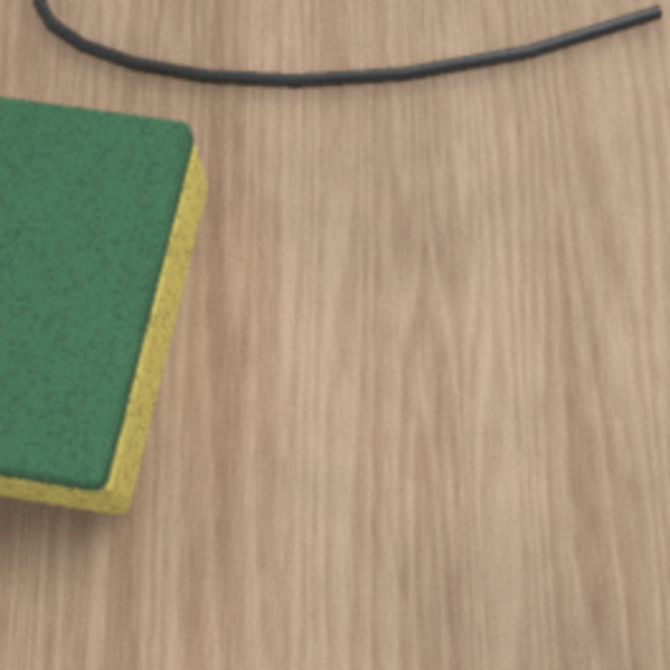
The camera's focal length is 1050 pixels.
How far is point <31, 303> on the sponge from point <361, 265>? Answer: Roughly 78 millimetres in a straight line.
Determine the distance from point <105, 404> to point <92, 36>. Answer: Just about 117 millimetres.
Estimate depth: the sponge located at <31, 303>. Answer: Roughly 227 millimetres from the viewpoint.
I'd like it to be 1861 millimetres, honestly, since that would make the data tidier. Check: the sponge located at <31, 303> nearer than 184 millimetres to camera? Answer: no
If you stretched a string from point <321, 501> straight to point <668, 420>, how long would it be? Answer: Straight line: 82 millimetres.
